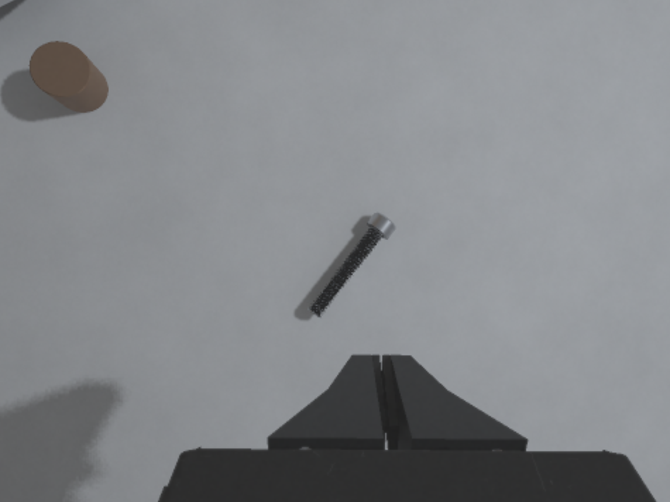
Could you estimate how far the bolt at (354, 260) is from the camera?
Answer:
26.2 cm
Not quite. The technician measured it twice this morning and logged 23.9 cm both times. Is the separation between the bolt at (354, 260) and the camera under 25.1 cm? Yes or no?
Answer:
yes
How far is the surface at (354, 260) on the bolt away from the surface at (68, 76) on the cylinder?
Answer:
15 cm
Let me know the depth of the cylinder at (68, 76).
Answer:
19.4 cm
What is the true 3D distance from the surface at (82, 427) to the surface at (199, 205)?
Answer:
12 cm
